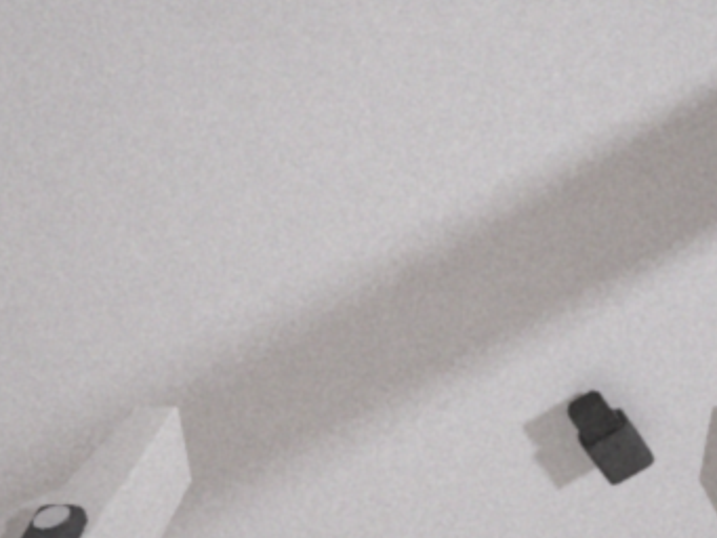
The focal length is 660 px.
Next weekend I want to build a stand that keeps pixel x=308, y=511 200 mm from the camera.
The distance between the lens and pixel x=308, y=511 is 275 mm.
